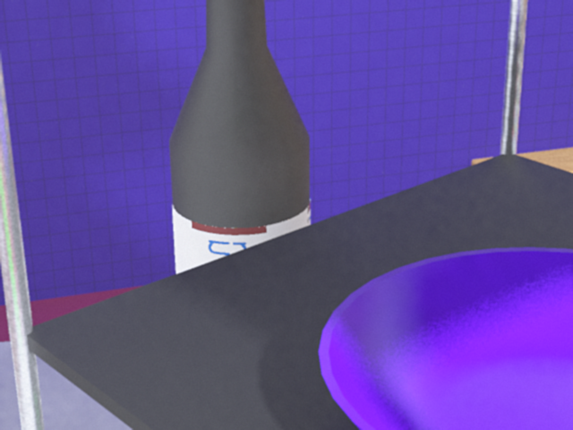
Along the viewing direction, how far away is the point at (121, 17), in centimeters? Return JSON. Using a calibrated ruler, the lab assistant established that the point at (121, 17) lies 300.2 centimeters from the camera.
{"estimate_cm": 300.2}
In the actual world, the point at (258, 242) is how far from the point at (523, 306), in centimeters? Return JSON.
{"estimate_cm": 23.7}
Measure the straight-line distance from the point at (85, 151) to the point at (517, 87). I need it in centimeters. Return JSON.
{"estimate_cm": 256.8}
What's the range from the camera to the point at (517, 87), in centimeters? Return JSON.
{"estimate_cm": 64.7}
